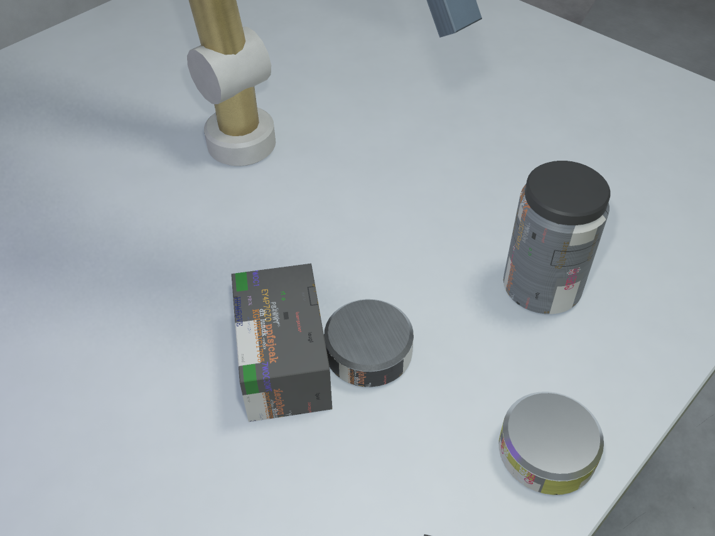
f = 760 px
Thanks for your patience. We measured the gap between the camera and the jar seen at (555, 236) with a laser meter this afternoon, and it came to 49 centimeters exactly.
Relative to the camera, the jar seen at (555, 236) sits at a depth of 49 centimeters.
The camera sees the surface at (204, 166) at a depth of 67 centimeters.
